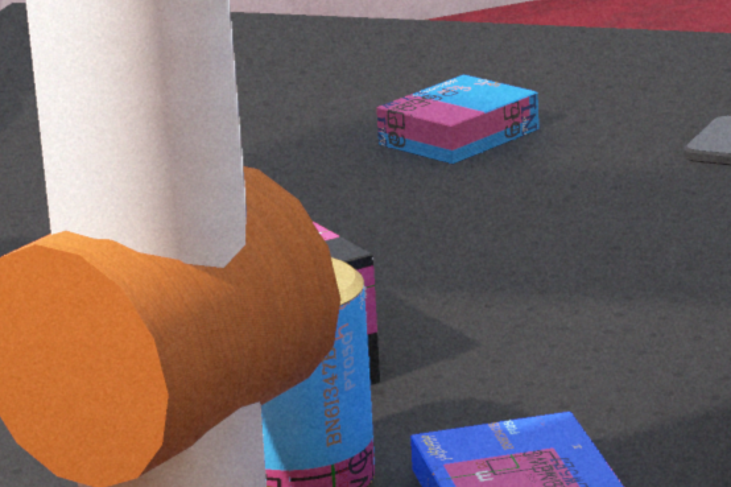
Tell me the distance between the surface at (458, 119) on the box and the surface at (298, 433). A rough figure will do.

52cm

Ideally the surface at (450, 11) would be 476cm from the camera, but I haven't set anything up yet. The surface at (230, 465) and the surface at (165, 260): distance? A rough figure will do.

10cm

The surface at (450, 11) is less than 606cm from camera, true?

yes

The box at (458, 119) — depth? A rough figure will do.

185cm

